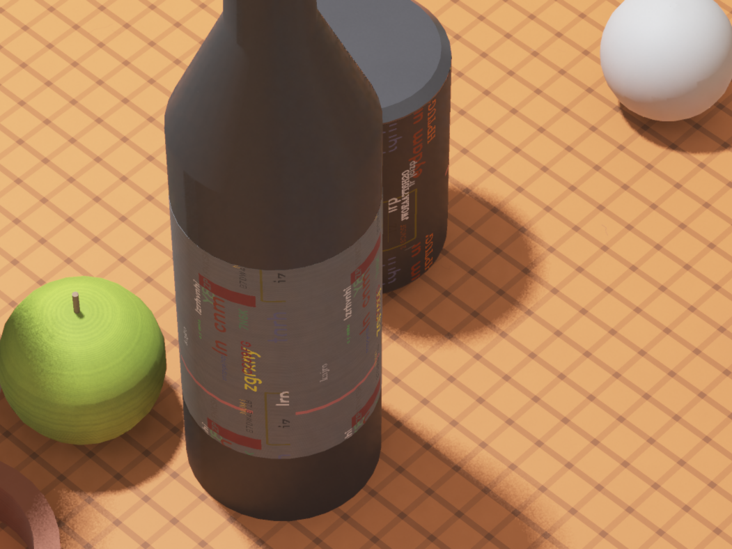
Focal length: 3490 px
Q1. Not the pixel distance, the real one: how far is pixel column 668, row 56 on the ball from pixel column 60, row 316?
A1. 0.9 ft

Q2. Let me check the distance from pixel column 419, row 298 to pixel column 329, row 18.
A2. 0.4 ft

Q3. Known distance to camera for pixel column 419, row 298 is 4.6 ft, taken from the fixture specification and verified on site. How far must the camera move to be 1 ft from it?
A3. 3.6 ft

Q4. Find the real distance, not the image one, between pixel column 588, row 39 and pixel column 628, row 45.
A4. 0.2 ft

